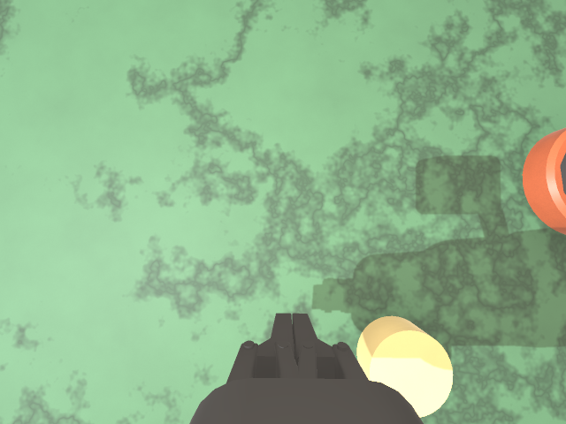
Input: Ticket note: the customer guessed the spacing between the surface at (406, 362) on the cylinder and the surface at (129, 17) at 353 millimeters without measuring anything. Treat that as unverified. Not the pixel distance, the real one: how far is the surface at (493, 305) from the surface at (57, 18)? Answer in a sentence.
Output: A string stretched from the surface at (493, 305) to the surface at (57, 18) would measure 431 millimeters.
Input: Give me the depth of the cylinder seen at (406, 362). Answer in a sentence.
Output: The depth of the cylinder seen at (406, 362) is 153 millimeters.
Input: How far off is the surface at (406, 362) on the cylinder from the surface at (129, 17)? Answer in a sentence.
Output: The vector from the surface at (406, 362) on the cylinder to the surface at (129, 17) has a length of 344 millimeters.
